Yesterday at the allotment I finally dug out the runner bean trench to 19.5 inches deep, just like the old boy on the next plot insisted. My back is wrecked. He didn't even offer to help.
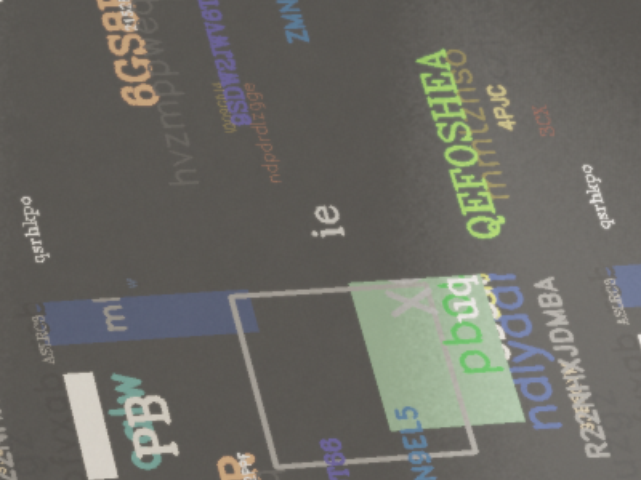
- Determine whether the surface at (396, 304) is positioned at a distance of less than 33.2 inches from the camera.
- Yes.
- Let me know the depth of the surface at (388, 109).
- Around 29.1 inches.
